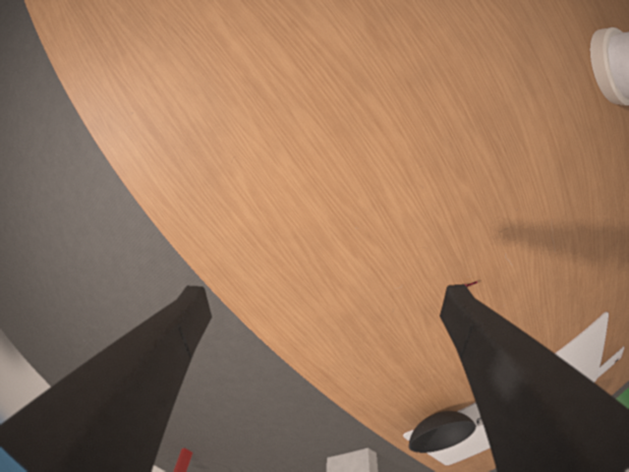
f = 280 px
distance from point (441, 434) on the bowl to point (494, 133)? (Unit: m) approximately 0.469 m
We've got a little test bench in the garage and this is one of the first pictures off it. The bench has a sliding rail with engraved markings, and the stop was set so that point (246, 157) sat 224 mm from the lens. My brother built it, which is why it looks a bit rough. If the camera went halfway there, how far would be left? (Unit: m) 0.112 m
